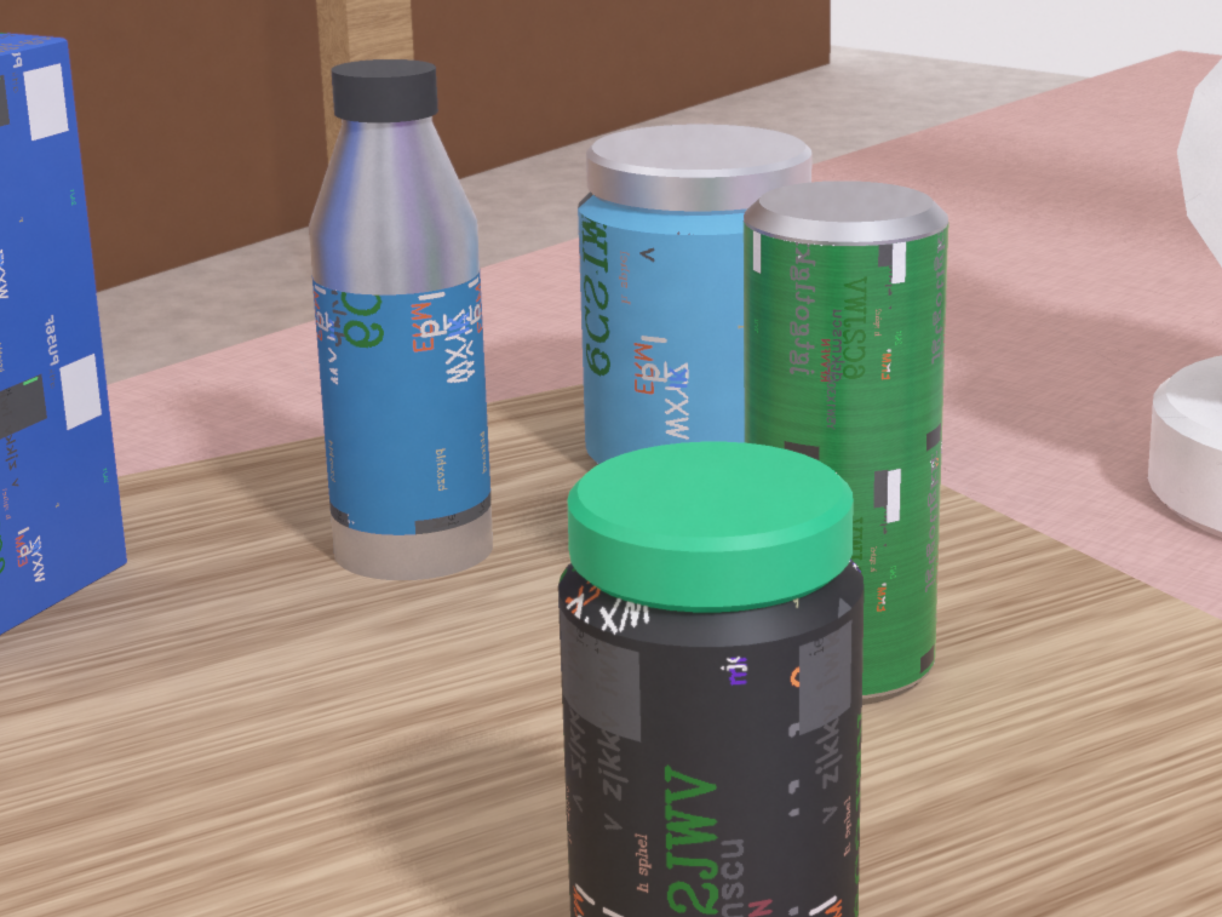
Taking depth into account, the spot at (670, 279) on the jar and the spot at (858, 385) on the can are 6.5 in apart.
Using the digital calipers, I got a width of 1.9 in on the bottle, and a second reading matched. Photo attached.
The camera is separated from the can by 21.5 in.
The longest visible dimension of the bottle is 6.1 in.
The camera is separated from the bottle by 24.9 in.
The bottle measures 1.9 in across.
